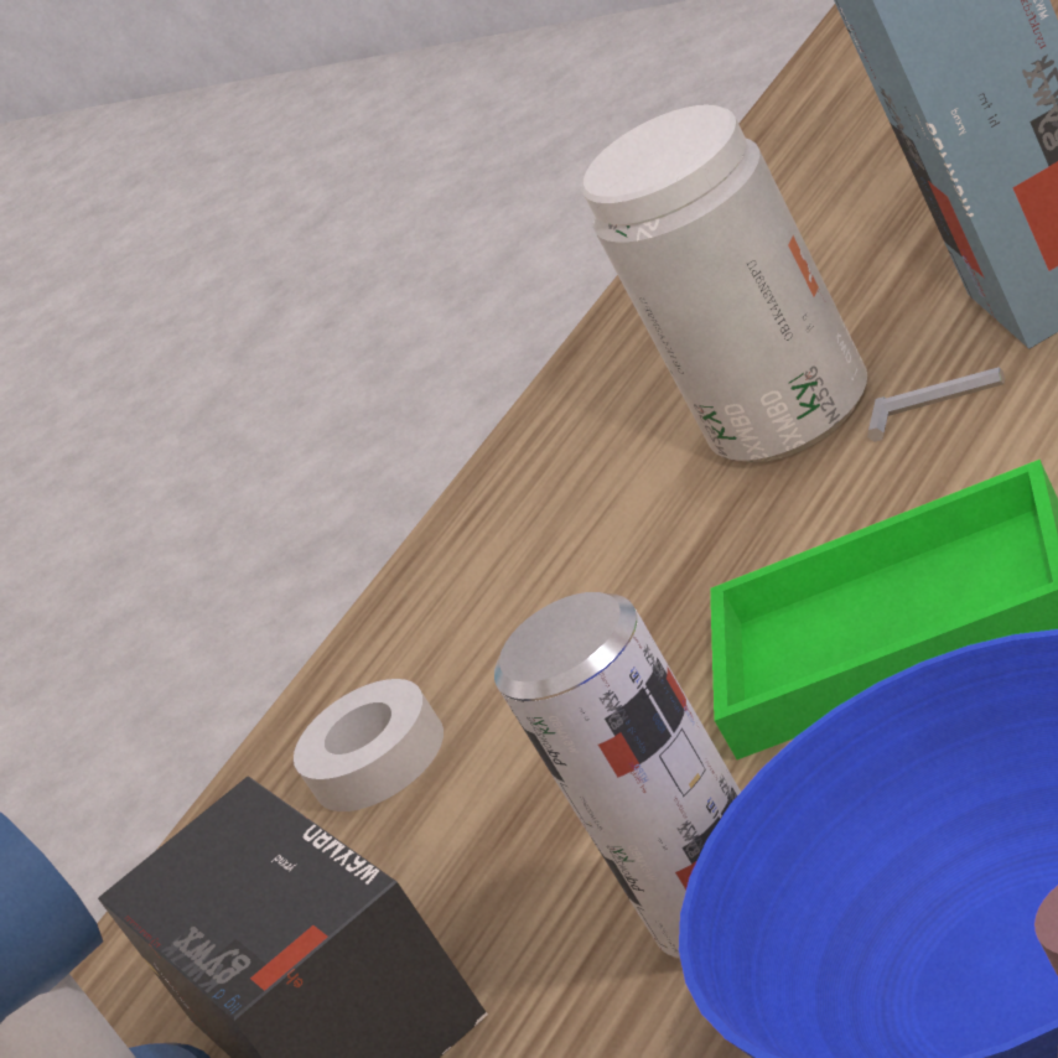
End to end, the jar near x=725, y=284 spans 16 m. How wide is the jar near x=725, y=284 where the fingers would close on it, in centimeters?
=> 7.8 cm.
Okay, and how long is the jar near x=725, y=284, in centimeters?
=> 16 m can't be right. It looks like about 16 cm.
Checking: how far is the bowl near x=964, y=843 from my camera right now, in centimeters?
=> 92.2 cm.
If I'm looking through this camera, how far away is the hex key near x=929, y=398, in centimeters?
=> 119 cm.
